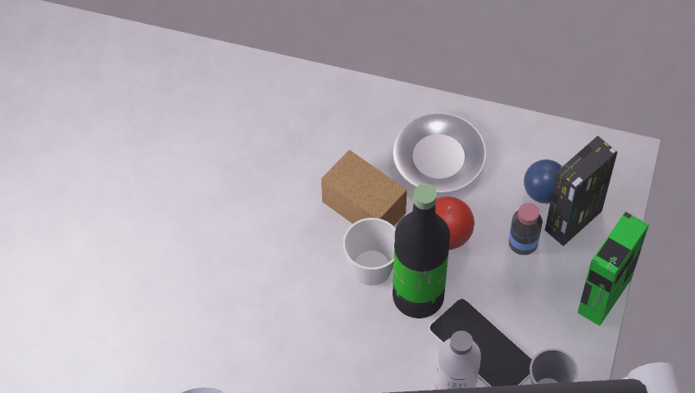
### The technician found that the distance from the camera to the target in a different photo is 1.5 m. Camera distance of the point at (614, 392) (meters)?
roughly 1.8 m

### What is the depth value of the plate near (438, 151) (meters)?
roughly 2.5 m

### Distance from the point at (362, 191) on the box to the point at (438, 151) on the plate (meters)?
roughly 0.2 m

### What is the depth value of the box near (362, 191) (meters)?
roughly 2.4 m

